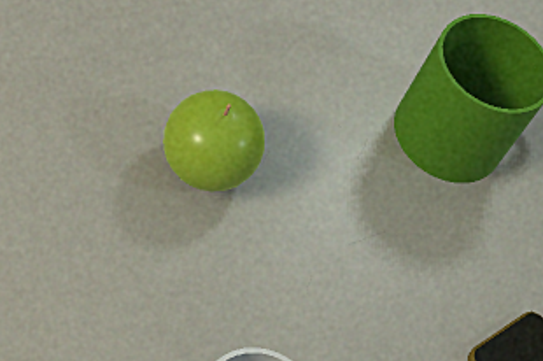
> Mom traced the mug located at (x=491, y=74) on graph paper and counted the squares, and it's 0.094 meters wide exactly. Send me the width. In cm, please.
9.4 cm
